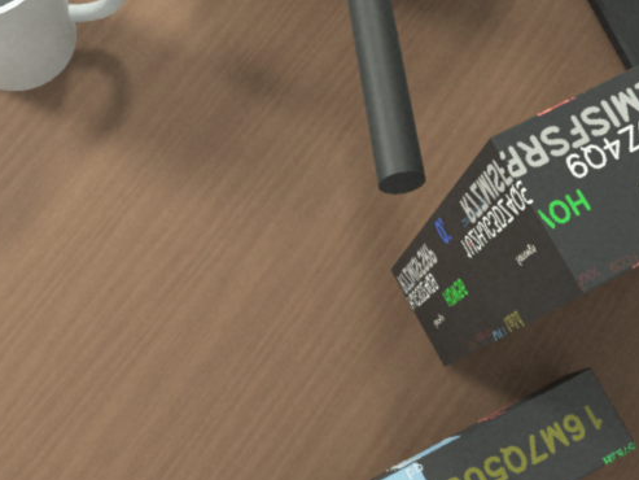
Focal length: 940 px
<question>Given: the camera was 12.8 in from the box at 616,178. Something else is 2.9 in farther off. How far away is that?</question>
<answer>15.7 in</answer>
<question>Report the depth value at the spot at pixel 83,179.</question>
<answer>~20.7 in</answer>
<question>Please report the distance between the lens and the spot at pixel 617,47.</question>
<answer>~22.5 in</answer>
